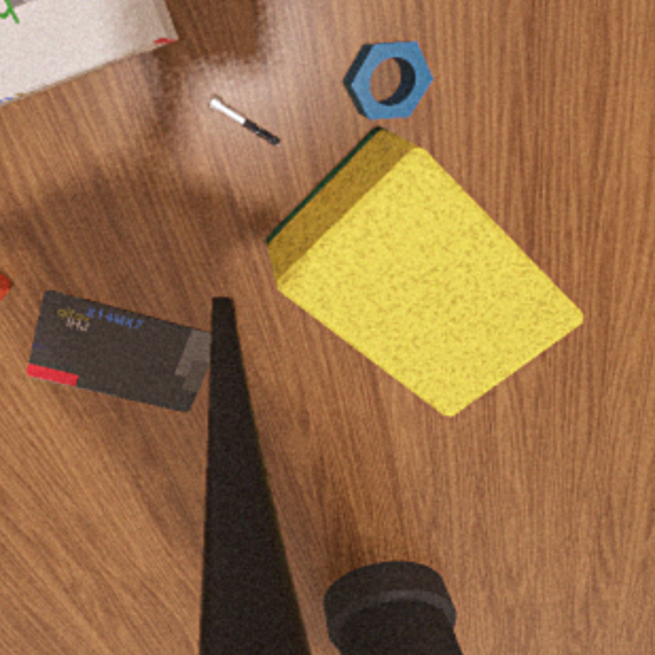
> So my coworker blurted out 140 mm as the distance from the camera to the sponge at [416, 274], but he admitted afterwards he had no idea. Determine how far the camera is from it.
163 mm
